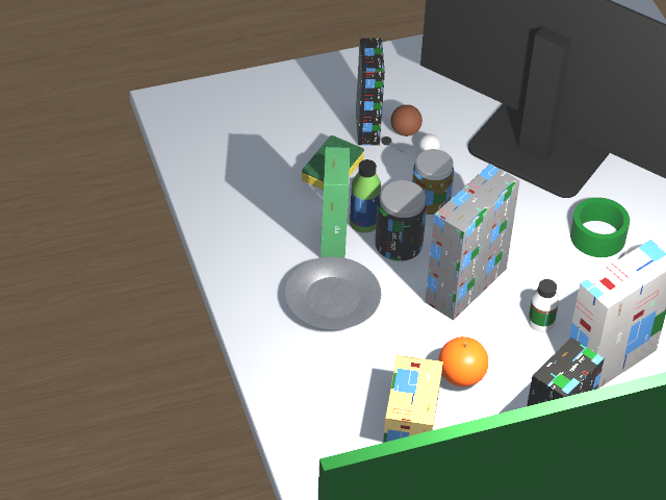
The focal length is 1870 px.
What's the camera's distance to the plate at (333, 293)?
I'd say 3.1 m.
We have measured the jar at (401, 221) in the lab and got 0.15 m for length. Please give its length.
0.15 m end to end.
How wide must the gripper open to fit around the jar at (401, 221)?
0.09 m
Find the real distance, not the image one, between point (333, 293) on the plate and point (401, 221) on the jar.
I get 0.18 m.
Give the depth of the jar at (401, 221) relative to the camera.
The depth is 3.35 m.
